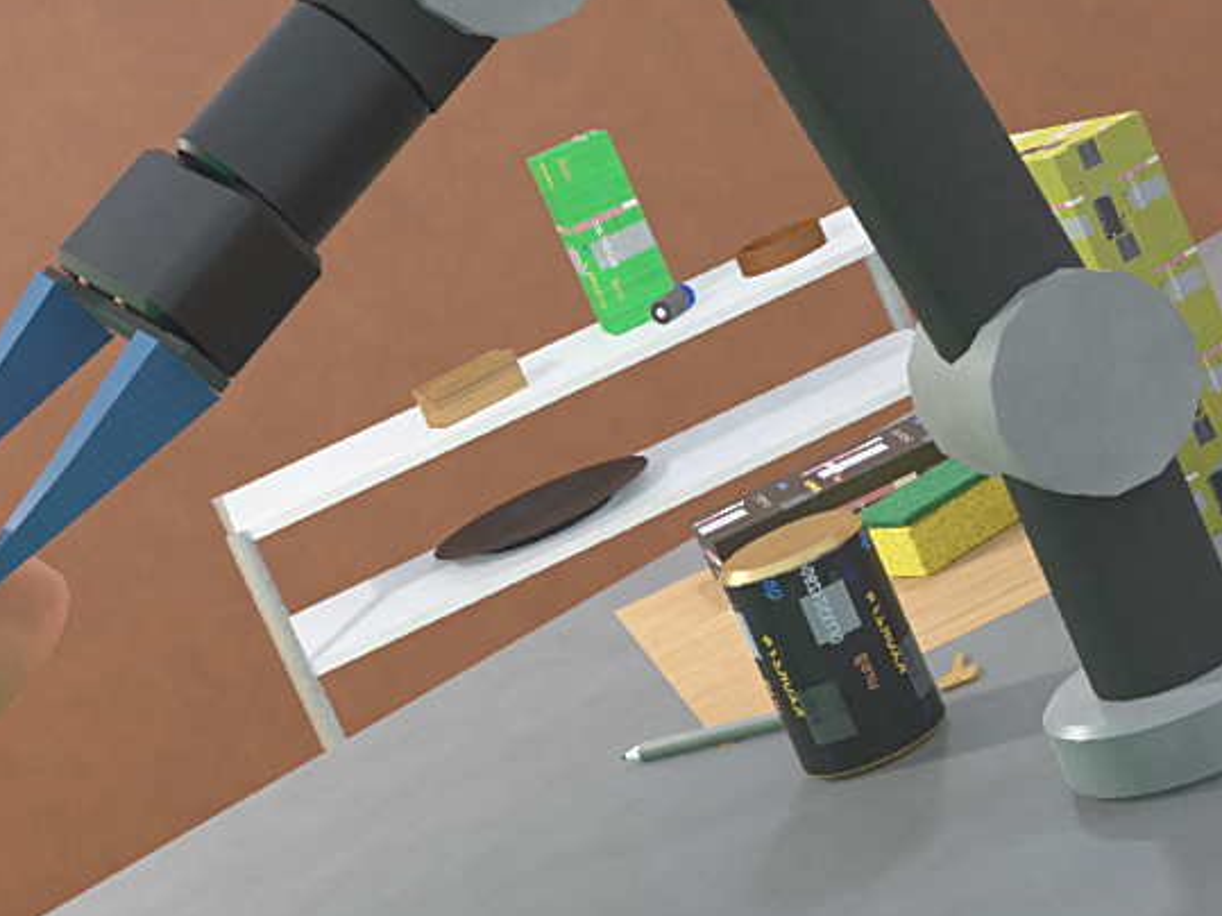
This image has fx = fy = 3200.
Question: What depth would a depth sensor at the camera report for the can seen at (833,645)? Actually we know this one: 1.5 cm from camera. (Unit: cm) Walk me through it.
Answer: 1.5 cm can't be right, so I'll go by the picture.
Actual span ≈ 12.1 cm
Edges: (782, 529), (886, 766)
Span in the image = √((886 - 782)² + (766 - 529)²) = 259 px
Distance = focal length × actual span / span in the image = 3200 × 12.1 / 259 = 149.5 cm
